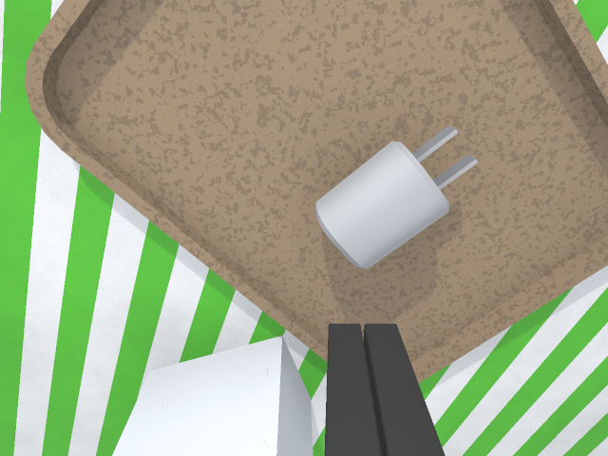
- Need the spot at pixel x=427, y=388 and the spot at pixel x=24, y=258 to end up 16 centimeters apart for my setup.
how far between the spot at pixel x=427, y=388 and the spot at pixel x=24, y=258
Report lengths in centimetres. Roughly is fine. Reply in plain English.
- Straight line: 20 centimeters.
